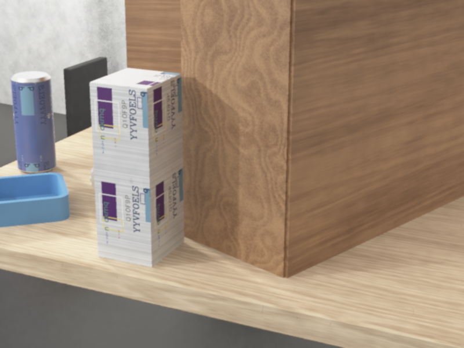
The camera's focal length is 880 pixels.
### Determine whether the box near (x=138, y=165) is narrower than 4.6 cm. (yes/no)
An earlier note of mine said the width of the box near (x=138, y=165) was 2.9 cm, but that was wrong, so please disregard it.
No

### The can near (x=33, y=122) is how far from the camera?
118.3 cm

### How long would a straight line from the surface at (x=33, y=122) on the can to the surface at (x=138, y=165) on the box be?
33.8 cm

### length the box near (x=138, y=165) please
20.7 cm

